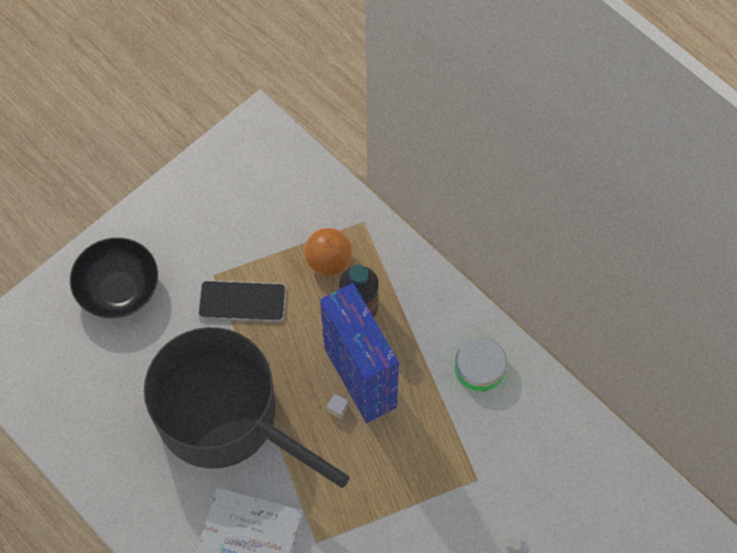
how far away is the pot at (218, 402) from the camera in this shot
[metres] 2.29
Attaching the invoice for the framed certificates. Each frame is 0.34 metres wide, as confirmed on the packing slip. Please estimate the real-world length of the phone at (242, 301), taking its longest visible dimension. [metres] 0.14
